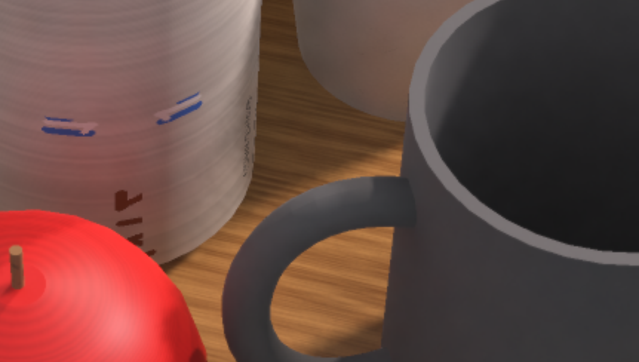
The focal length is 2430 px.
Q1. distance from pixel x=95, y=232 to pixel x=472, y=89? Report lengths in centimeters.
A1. about 8.4 centimetres

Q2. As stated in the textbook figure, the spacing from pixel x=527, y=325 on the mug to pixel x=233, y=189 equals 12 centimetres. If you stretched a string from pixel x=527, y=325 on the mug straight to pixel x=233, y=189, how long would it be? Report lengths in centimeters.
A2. 12 centimetres

